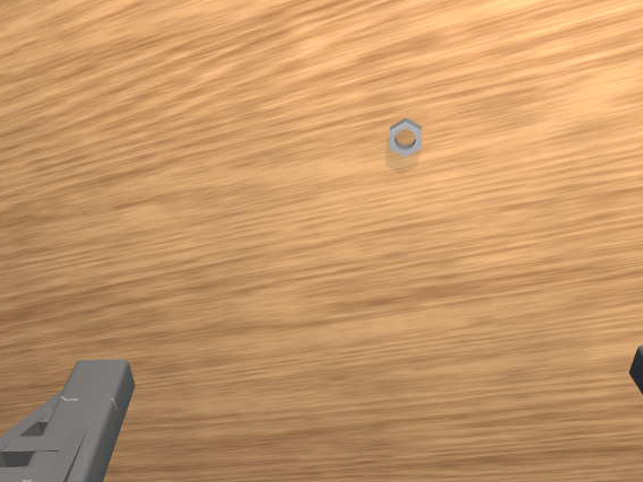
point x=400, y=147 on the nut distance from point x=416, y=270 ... 9 centimeters
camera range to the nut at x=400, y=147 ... 37 centimeters
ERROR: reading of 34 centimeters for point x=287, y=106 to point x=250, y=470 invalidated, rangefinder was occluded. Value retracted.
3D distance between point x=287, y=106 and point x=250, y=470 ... 33 centimeters
